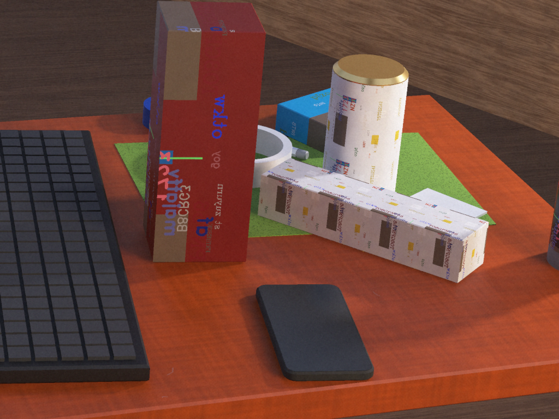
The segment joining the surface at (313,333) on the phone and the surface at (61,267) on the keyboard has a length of 0.21m.
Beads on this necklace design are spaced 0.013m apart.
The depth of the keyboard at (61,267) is 1.61m.
